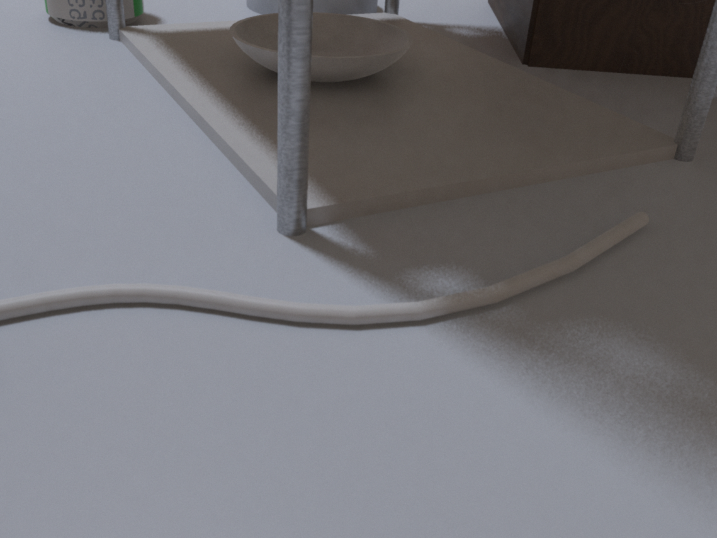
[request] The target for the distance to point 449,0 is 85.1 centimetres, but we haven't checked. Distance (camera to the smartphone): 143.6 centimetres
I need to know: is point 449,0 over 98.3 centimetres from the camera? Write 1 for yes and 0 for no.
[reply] 0
